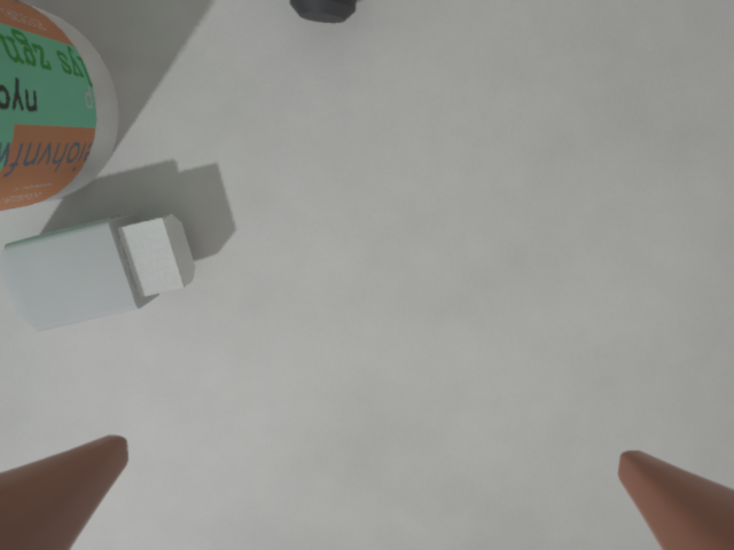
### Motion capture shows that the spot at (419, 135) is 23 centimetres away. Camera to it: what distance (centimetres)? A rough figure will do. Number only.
23

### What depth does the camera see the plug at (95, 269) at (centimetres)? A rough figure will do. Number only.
22

